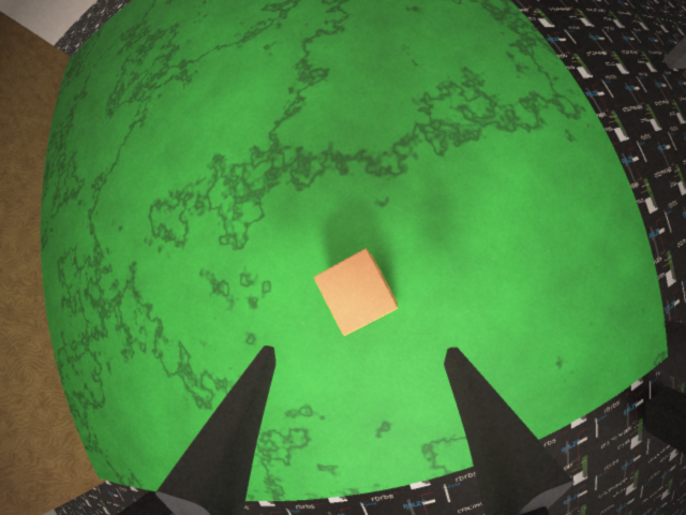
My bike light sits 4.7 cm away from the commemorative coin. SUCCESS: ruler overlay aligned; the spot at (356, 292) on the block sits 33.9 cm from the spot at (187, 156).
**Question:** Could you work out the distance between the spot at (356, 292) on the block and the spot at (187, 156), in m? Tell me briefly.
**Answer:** From what you told me, 0.339 m.

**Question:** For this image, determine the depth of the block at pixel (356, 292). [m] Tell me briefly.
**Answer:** The camera is 0.265 m from the block at pixel (356, 292).

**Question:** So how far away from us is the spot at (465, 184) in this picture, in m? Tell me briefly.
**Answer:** Depth: 0.324 m.

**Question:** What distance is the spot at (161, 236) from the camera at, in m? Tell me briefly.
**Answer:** Depth: 0.395 m.

